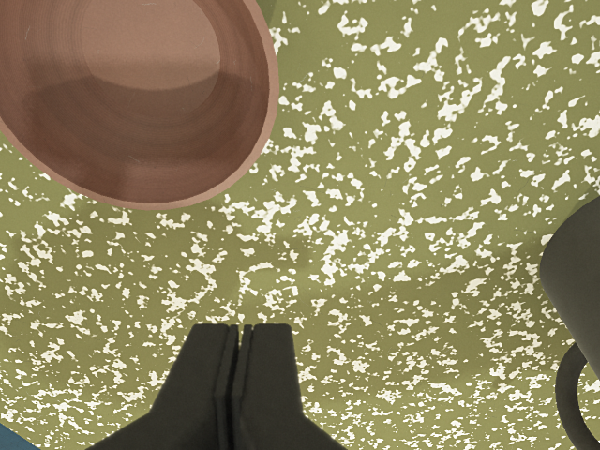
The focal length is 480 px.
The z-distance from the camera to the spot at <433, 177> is 0.206 m.
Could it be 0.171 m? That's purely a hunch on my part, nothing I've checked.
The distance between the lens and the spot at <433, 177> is 0.206 m.
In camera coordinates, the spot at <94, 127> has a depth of 0.179 m.
